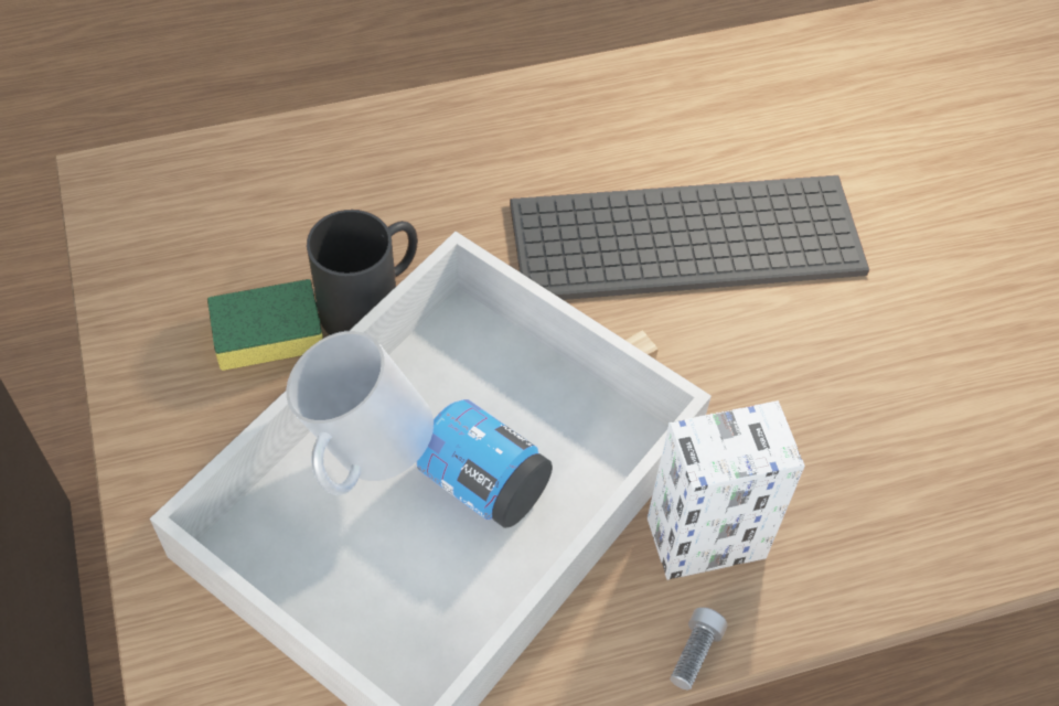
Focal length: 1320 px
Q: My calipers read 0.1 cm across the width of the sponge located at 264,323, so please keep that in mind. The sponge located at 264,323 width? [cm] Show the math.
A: 0.1 cm can't be right, so I'll go by the picture.
Depth ≈ 126.9 cm
Endpoints: (212, 334), (316, 314)
Apparent size = √((316 − 212)² + (334 − 314)²) = 106 px
True size = depth × apparent size / focal length = 126.9 × 106 / 1320 = 10.2 cm
